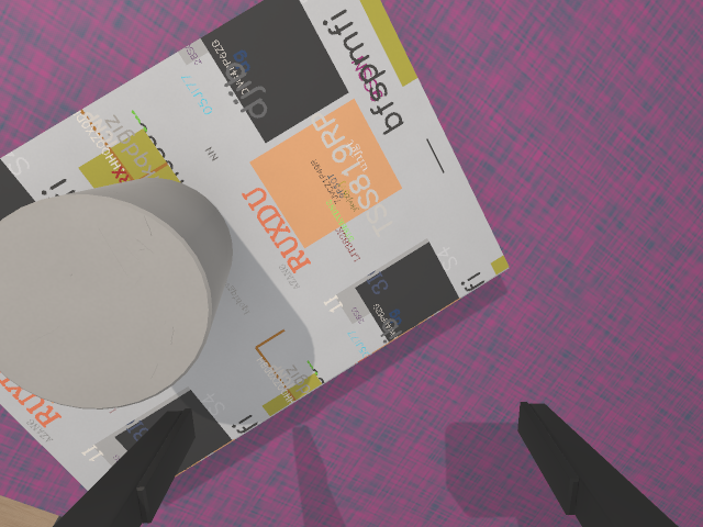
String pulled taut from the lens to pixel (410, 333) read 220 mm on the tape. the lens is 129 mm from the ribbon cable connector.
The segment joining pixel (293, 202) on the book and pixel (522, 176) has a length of 114 mm.
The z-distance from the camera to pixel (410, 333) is 220 mm.
